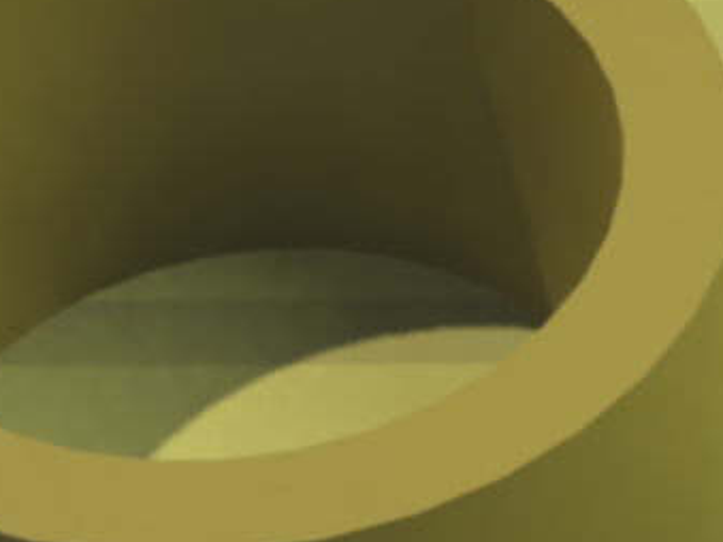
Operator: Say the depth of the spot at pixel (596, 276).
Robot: Roughly 15.5 in.
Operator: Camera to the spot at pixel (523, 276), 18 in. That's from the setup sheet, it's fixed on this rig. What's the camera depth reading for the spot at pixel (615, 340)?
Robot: The camera is 15.3 in from the spot at pixel (615, 340).
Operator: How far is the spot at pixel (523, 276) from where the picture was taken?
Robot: The camera is 18 in from the spot at pixel (523, 276).
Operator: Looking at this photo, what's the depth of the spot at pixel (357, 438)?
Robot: The depth is 15.1 in.
